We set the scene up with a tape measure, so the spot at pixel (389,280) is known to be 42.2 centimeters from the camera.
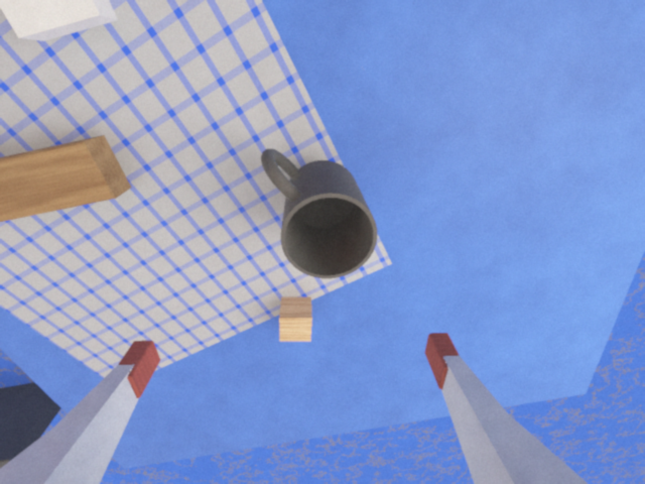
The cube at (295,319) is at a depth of 38.8 centimeters.
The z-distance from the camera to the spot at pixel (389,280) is 42.2 centimeters.
